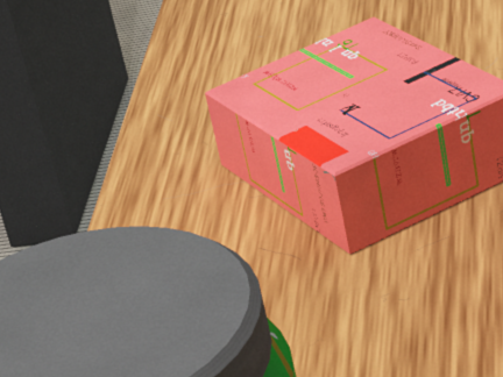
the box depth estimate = 591 millimetres
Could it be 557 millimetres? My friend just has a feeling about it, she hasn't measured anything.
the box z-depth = 591 millimetres
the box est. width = 88 millimetres
